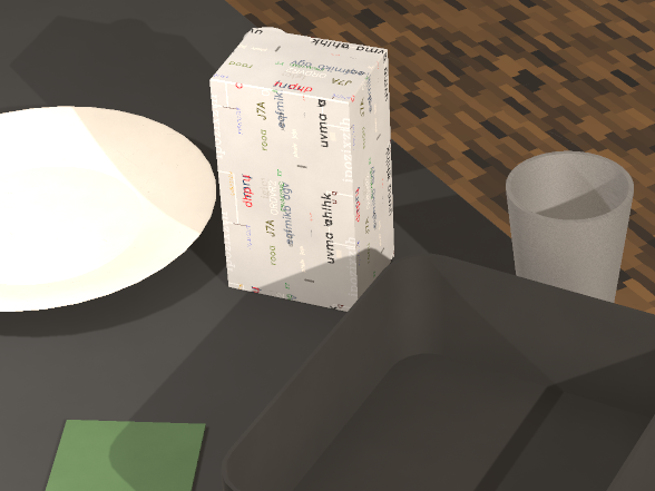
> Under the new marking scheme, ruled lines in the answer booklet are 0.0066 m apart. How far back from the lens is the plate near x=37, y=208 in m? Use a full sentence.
The plate near x=37, y=208 is at a depth of 1.446 m.
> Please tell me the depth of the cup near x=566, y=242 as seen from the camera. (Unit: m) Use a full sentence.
The camera sees the cup near x=566, y=242 at a depth of 1.228 m.
